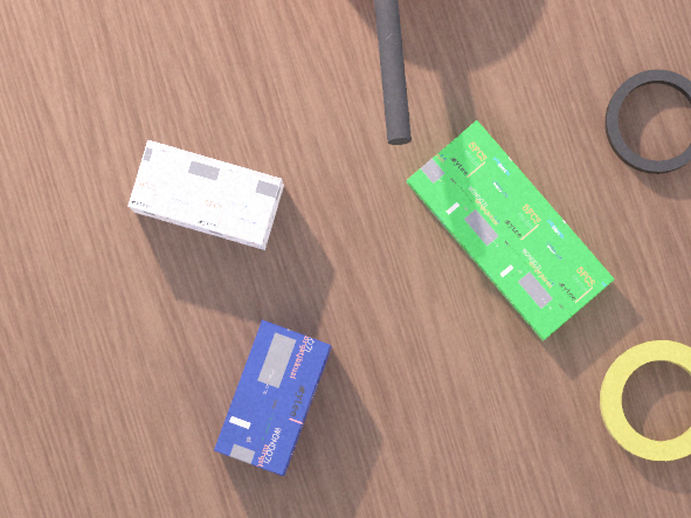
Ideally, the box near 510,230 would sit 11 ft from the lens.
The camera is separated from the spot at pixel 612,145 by 9 ft.
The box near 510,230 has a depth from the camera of 9 ft.
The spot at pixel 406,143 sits 9 ft from the camera.
